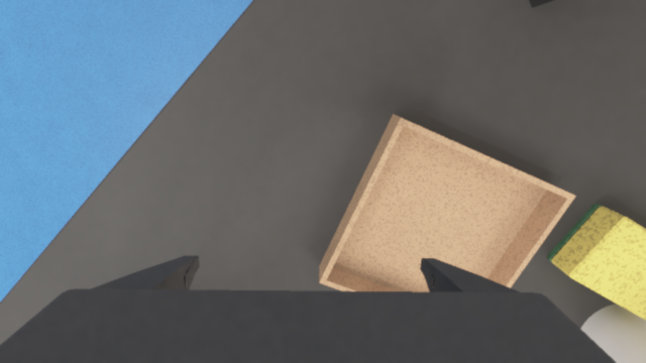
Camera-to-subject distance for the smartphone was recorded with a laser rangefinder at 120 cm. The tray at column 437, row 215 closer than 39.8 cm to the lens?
Yes.

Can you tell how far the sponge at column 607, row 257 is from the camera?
About 28.8 cm.

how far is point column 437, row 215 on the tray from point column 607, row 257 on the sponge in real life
About 15.1 cm.

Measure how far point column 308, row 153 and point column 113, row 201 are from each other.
About 19.2 cm.

